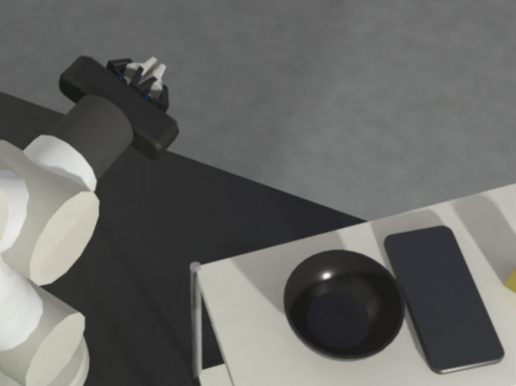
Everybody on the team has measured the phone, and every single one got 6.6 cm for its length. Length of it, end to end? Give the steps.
Actual span = 6.6 cm (from the question)
No estimate is needed, so the answer is 6.6 cm.
